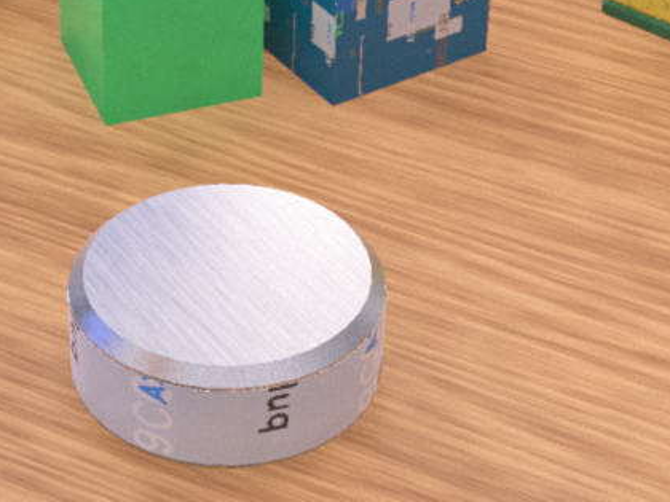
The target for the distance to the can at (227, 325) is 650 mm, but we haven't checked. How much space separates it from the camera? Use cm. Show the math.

Actual size ~ 8.2 cm
Edges: (69, 326), (383, 326)
Size in the image = 383 - 69 = 314 px
Focal length ~ 2190 px
Distance from the camera = focal length * actual size / size in the image = 2190 * 8.2 / 314 = 57.2 cm
